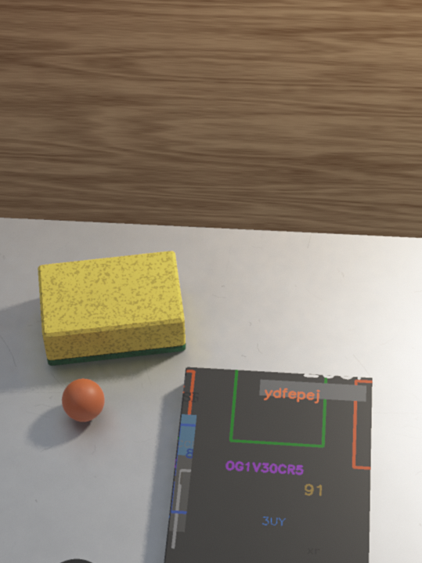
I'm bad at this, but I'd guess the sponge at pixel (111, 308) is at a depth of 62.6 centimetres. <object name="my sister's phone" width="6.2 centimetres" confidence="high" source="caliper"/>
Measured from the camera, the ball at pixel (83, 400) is 91.9 centimetres away.
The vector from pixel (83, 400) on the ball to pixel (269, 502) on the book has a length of 13.8 centimetres.
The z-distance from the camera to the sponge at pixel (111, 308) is 95.1 centimetres.
